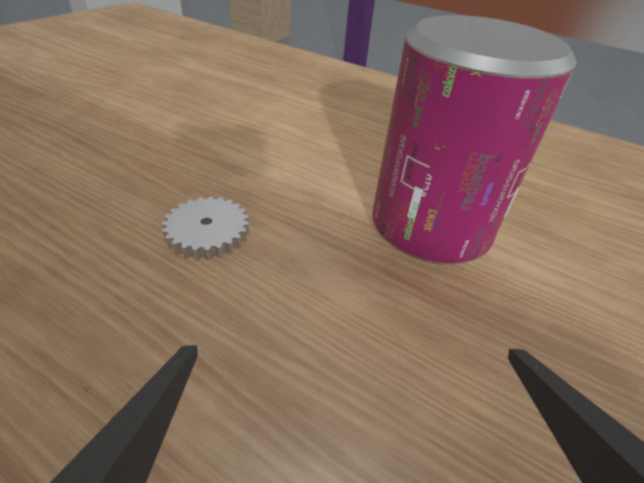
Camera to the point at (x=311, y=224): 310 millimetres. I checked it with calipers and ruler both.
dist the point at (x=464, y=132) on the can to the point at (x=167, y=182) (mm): 234
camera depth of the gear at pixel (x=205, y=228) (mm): 283
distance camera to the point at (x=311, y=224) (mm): 310
